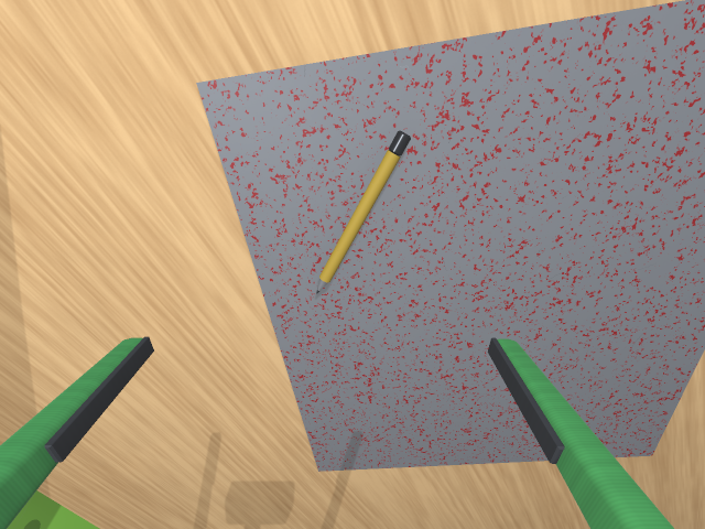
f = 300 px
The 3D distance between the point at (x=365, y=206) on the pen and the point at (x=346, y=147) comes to 3 cm.
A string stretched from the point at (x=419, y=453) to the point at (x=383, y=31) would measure 34 cm.
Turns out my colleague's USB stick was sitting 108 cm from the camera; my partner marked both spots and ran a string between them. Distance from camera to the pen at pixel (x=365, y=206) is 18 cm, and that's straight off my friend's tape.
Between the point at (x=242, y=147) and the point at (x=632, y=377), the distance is 34 cm.
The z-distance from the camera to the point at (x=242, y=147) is 18 cm.
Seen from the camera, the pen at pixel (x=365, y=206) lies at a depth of 18 cm.
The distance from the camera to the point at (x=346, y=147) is 17 cm.
